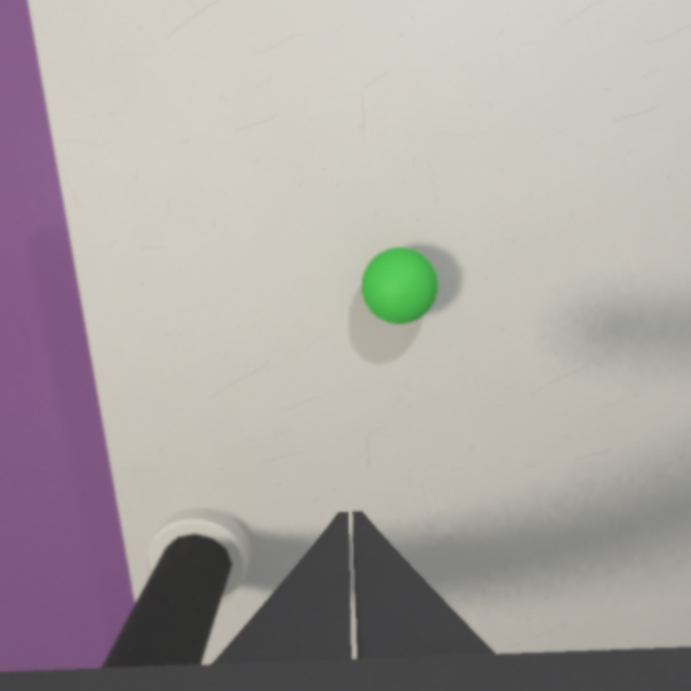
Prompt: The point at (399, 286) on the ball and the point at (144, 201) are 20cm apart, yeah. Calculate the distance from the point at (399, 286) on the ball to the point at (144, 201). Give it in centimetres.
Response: 20cm

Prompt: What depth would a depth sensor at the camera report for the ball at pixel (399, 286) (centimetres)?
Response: 33.6cm

